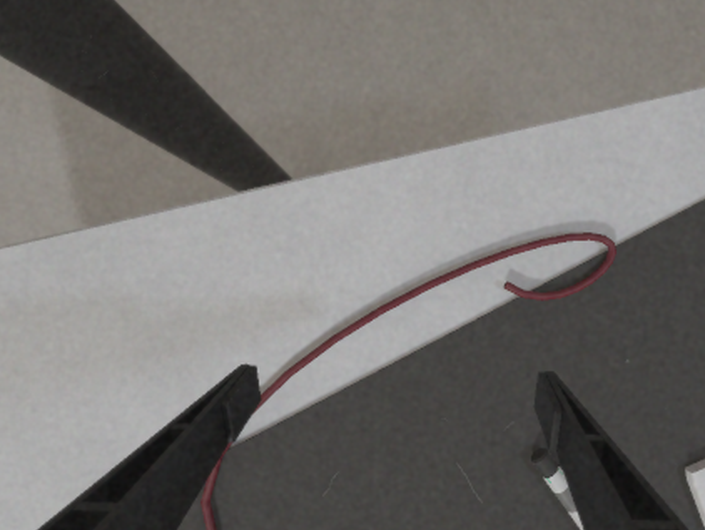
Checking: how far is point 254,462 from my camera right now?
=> 22 cm.
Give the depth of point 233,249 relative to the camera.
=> 23 cm.
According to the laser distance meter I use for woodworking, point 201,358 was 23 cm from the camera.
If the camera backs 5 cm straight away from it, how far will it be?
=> 28 cm.
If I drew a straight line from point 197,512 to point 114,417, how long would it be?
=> 7 cm.
